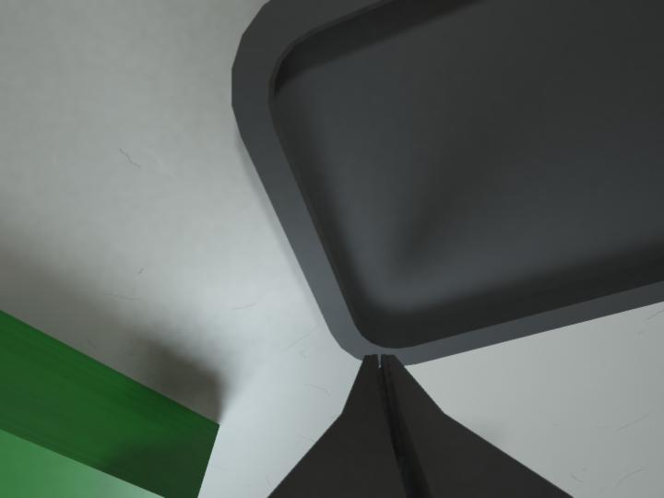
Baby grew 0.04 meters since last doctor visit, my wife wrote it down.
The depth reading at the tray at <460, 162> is 0.09 meters.
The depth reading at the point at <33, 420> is 0.1 meters.
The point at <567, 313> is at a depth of 0.1 meters.
